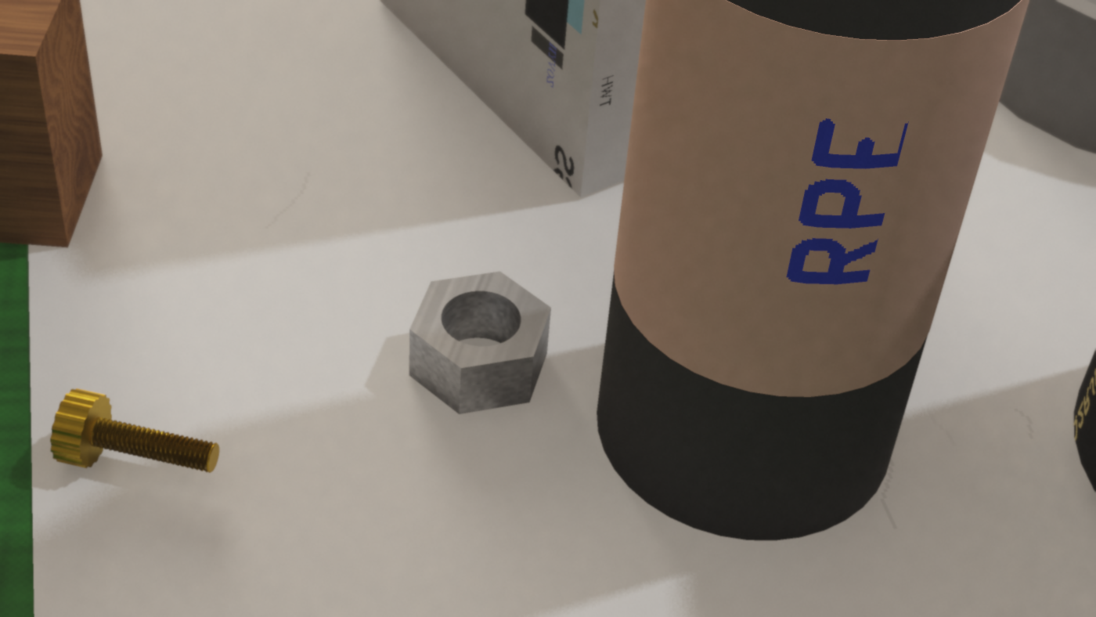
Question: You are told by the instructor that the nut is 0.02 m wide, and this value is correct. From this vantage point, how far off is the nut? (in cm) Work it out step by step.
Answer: Physical span = 2.0 cm (given)
Endpoints: (409, 341), (547, 343)
Apparent span = sqrt((547 - 409)^2 + (343 - 341)^2) = 138 px
Focal length ≈ 1730 px
Depth = focal length * physical span / apparent span = 1730 * 2.0 / 138 = 25.1 cm
